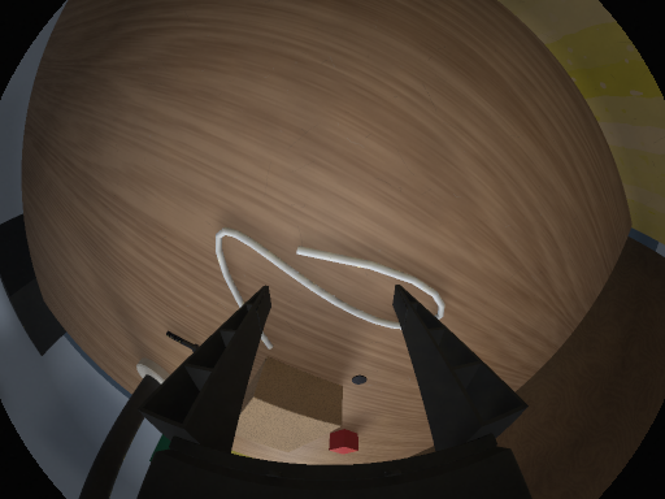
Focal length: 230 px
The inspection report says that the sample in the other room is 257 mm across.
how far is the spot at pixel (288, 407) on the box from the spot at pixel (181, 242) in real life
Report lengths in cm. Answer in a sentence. As the crow flies, the spot at pixel (288, 407) on the box to the spot at pixel (181, 242) is 19.8 cm.
